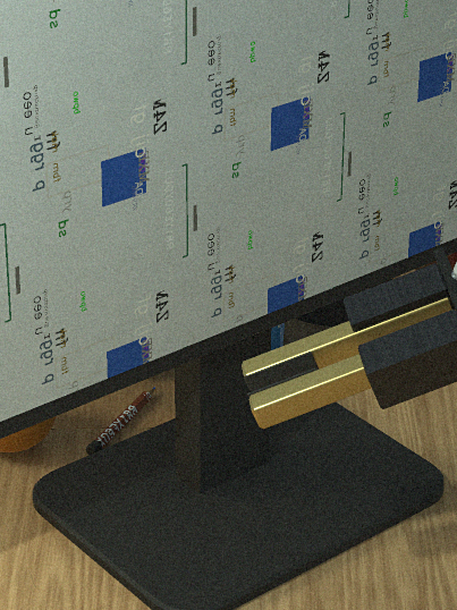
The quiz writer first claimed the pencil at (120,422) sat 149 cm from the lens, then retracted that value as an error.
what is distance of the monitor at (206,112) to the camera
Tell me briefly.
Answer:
In camera coordinates, the monitor at (206,112) has a depth of 95.3 cm.
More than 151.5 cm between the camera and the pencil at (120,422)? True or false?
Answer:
False
